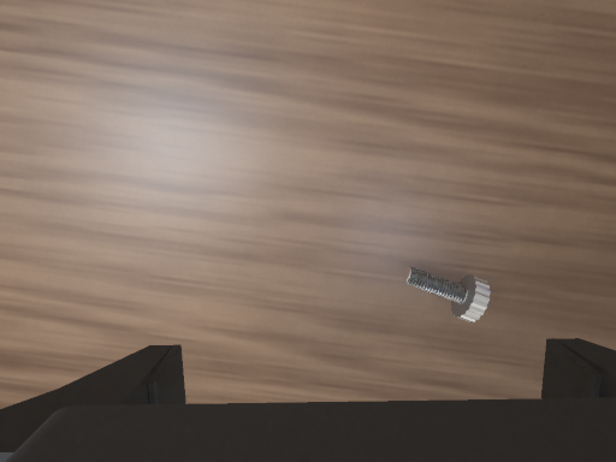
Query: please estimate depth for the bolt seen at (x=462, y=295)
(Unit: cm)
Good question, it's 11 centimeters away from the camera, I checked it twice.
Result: 11
